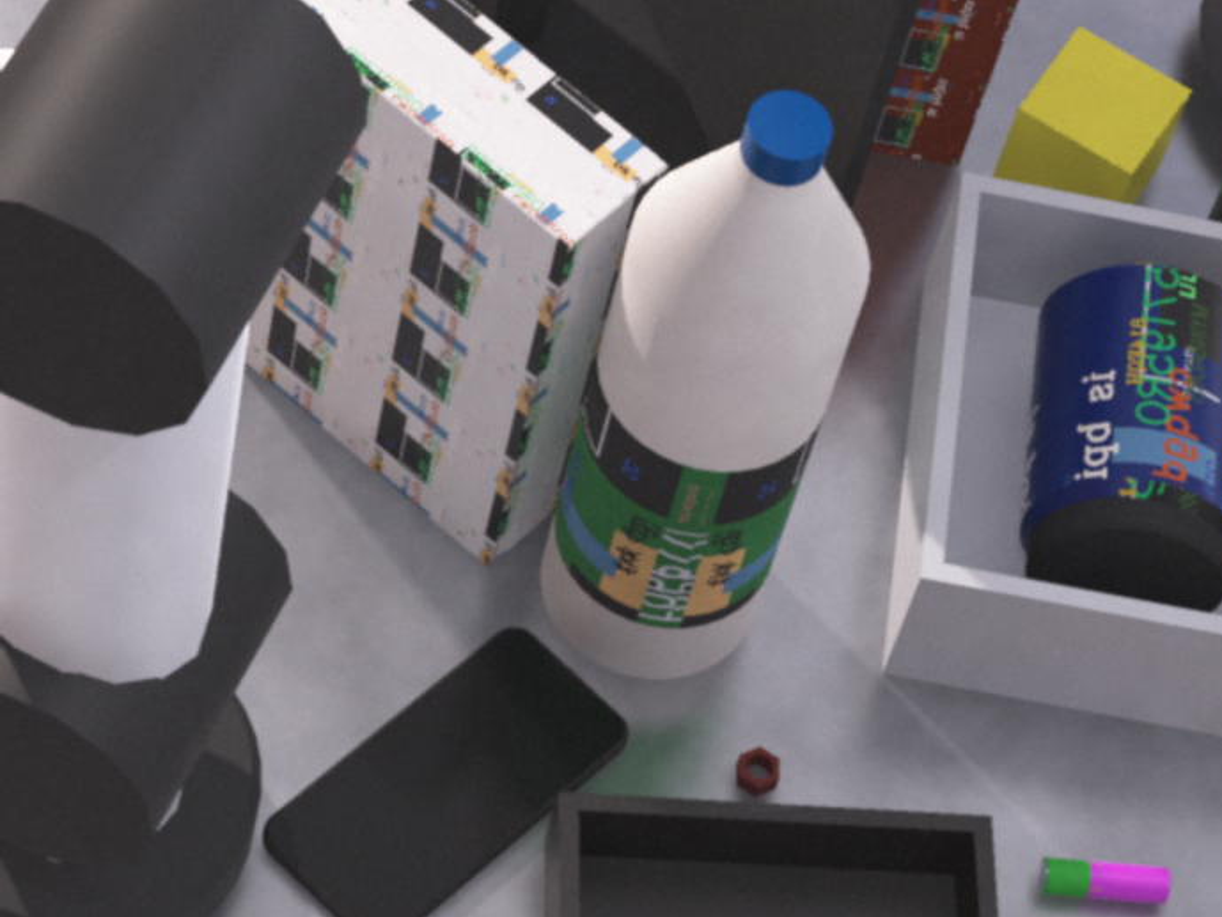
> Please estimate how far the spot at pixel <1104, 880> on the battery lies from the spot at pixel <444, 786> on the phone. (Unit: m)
0.26 meters
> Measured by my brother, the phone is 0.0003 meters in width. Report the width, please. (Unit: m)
It looks closer to 0.07 meters, so I'd double-check that 0.0003 meters.
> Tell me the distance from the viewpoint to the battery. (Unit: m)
1.78 meters
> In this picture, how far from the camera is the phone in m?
1.75 meters
